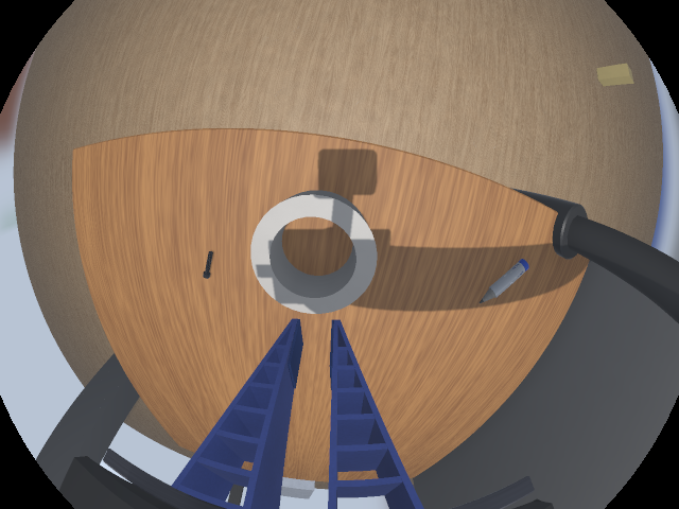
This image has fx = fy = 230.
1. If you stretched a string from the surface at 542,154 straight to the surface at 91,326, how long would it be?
about 3631 millimetres
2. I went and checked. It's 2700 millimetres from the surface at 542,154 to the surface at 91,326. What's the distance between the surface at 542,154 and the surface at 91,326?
2700 millimetres
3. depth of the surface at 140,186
about 156 millimetres
